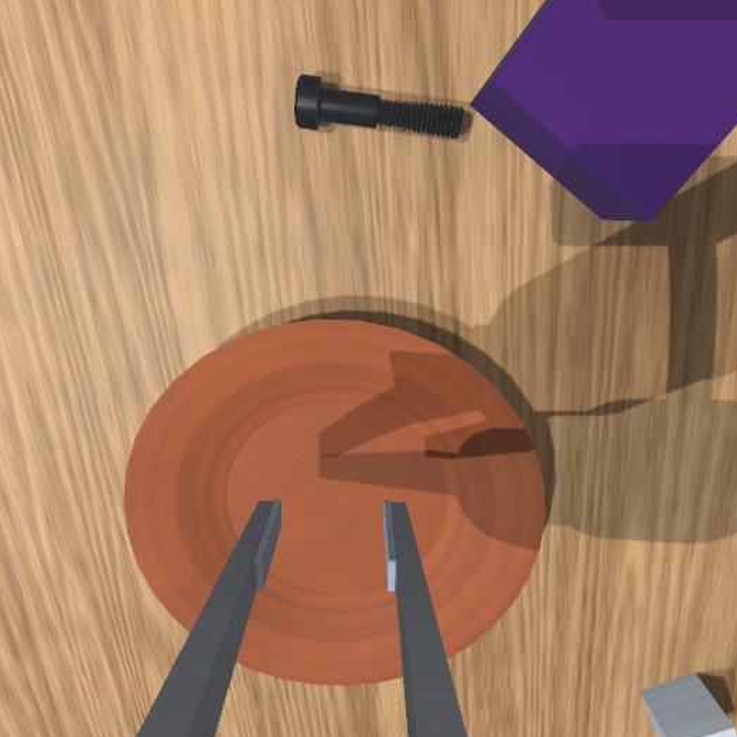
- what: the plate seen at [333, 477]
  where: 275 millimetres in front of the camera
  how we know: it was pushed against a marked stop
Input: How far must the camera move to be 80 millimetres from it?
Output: 195 millimetres
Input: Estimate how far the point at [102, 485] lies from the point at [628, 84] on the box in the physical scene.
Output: 311 millimetres
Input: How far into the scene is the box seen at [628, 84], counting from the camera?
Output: 184 millimetres
